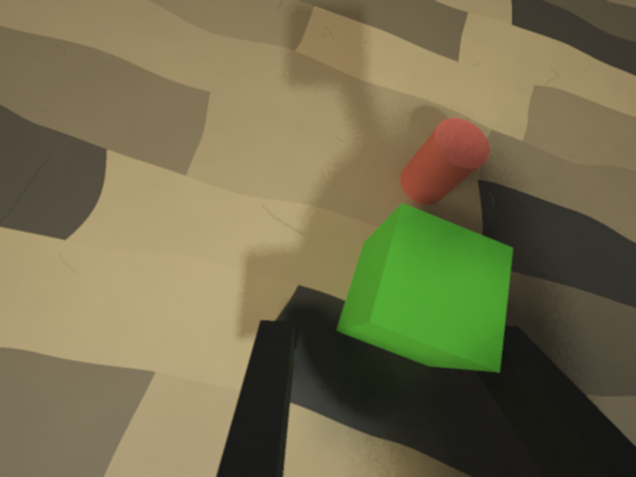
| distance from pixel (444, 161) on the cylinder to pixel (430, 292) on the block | 6.3cm. |
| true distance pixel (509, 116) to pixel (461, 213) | 8.5cm. |
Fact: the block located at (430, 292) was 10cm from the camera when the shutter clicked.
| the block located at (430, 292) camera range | 10cm. |
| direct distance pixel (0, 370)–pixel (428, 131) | 21.4cm. |
